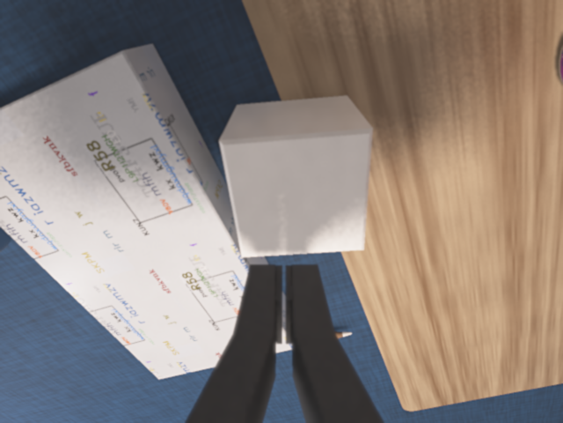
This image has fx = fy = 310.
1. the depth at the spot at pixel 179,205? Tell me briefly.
Maybe 15.5 centimetres.
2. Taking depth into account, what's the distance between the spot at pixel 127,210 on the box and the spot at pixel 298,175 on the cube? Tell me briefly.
About 9.2 centimetres apart.
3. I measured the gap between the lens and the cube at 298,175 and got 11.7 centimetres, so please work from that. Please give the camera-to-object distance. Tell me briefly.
It's 11.7 centimetres away.
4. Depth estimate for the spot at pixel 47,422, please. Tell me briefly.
33.1 centimetres.
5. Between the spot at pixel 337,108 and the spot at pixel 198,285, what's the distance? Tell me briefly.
Straight line: 12 centimetres.
